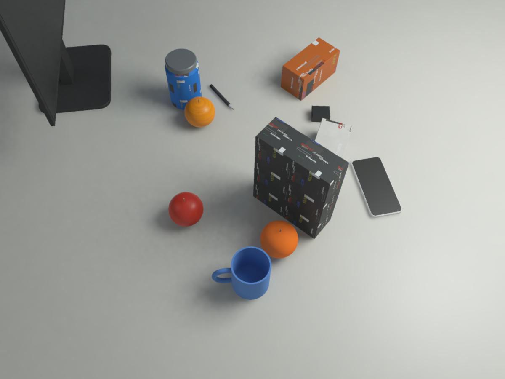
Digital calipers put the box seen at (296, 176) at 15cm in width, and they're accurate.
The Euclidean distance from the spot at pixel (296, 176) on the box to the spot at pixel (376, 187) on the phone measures 22cm.
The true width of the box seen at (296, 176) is 15cm.
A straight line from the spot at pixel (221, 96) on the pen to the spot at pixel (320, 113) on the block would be 20cm long.
